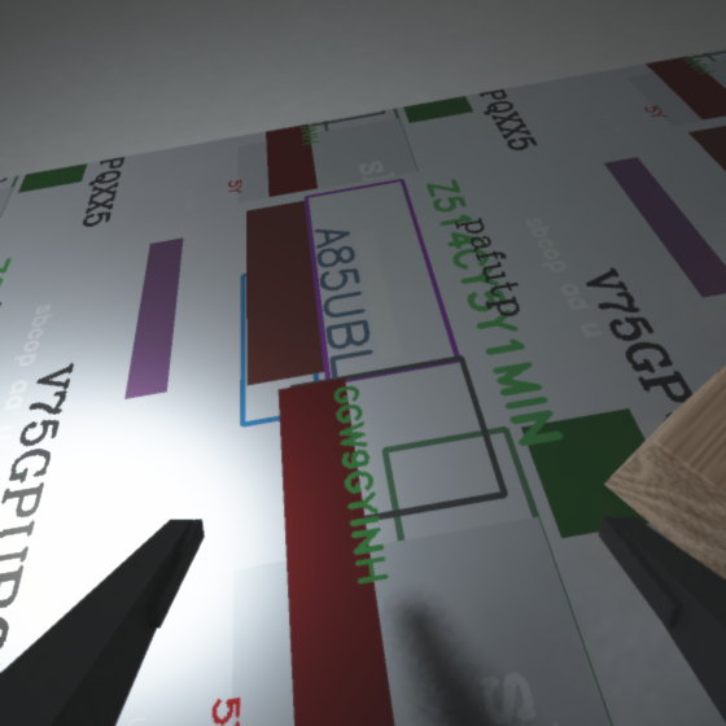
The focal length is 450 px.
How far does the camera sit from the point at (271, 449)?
About 20 cm.
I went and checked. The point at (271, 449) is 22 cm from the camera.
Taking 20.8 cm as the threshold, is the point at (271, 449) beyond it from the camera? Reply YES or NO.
YES.
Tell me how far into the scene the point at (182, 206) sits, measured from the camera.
About 32.9 cm.
